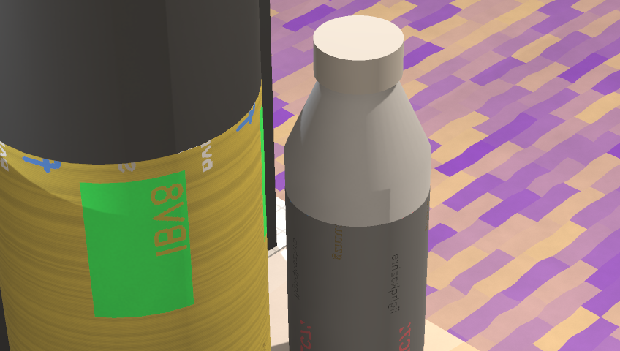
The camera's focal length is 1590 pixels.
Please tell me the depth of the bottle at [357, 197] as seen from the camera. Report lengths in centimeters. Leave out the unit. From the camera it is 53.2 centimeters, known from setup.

53.2

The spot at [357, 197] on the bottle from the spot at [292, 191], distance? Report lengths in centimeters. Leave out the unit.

2.7

